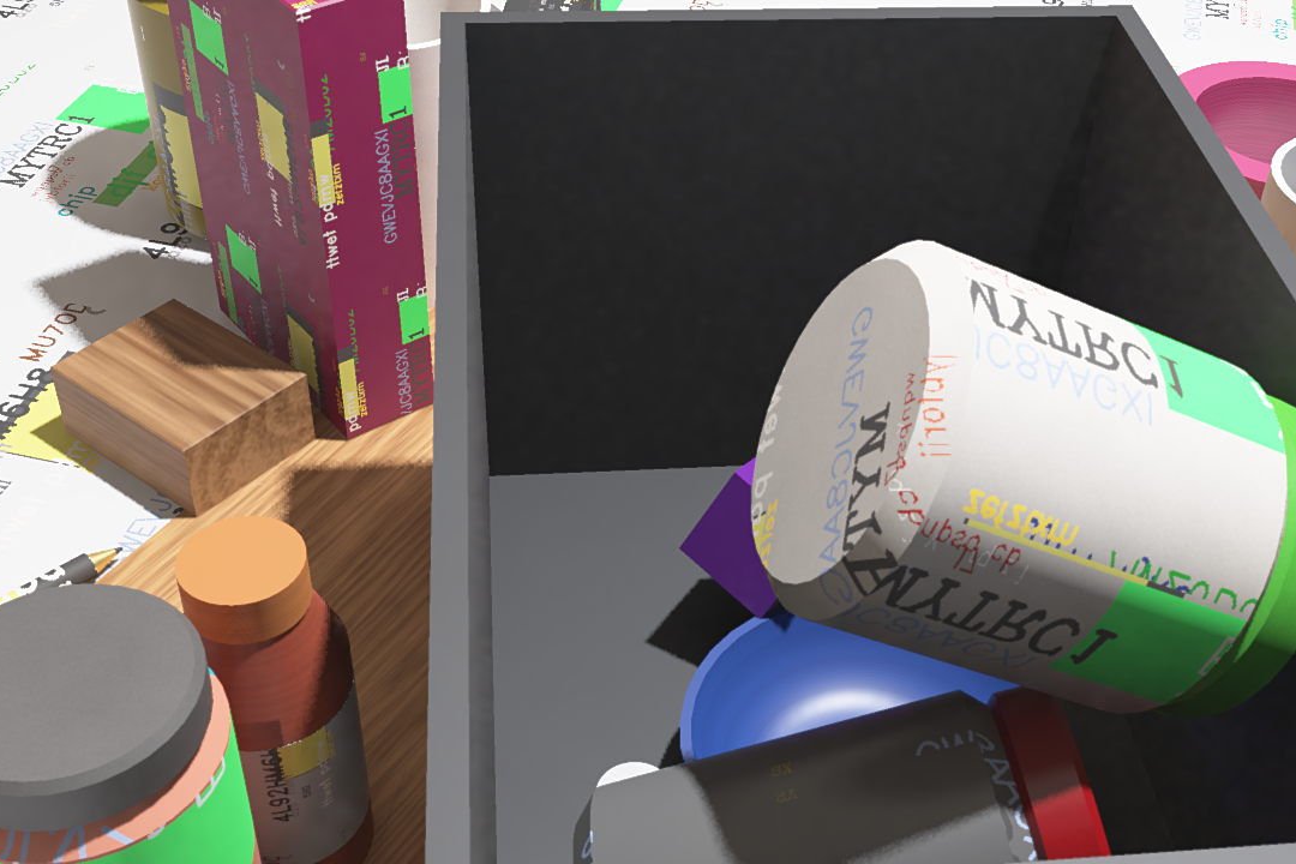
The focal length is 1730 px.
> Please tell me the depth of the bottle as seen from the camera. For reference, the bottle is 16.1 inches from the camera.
16.1 inches
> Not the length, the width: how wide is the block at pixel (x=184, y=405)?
2.9 inches
